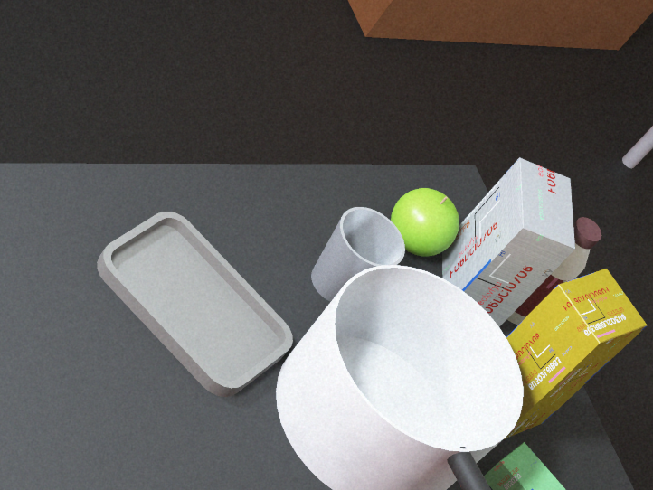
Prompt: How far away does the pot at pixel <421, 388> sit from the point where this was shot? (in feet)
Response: 6.1 ft.

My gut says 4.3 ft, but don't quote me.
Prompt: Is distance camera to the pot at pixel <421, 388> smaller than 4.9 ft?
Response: No.

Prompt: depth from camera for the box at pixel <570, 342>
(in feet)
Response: 5.8 ft.

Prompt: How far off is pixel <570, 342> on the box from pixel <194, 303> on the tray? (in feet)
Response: 1.2 ft.

